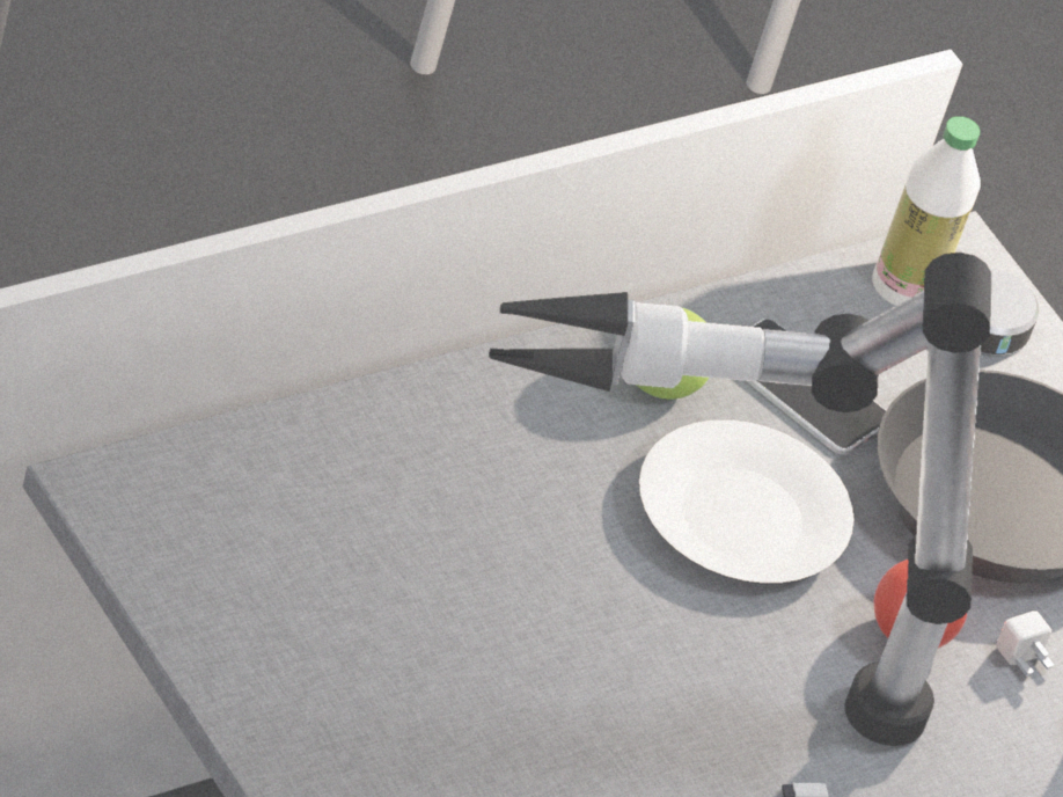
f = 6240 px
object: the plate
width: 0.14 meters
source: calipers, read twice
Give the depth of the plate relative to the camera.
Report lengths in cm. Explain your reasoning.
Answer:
Physical size = 14.0 cm (given)
Edges: (645, 462), (848, 540)
Size in pixels = √((848 - 645)² + (540 - 462)²) = 217 px
Depth = focal length × physical size / size in pixels = 6240 × 14.0 / 217 = 402.6 cm
